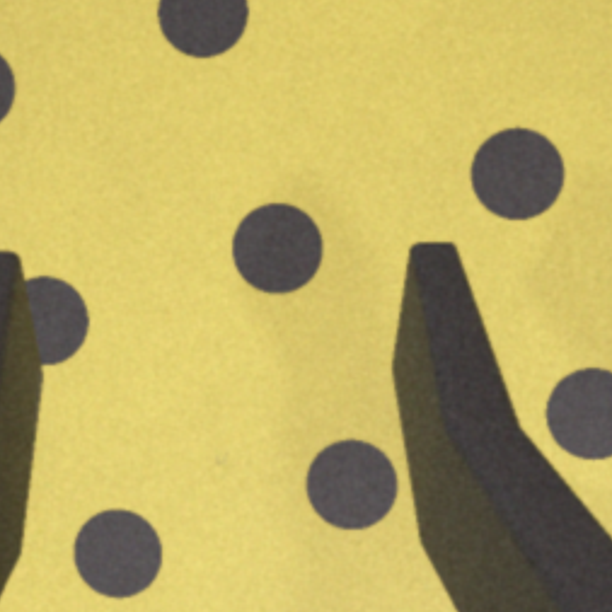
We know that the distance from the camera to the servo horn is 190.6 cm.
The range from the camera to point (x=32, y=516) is 17.6 cm.
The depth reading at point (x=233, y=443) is 17.5 cm.
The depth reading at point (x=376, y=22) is 16.7 cm.
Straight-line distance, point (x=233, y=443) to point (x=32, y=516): 3.4 cm.
